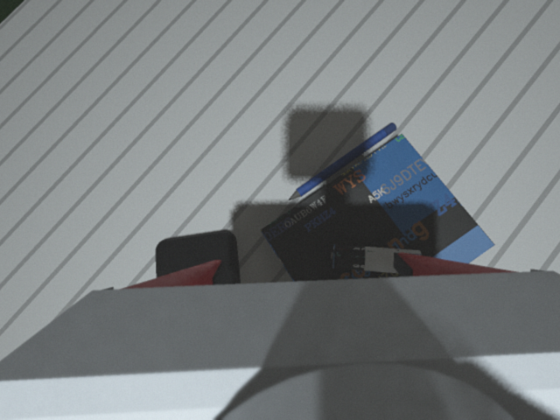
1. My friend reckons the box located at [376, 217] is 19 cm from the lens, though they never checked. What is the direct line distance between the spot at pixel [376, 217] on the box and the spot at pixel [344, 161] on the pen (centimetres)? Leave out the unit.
6.3
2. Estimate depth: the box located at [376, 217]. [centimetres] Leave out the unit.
25.4
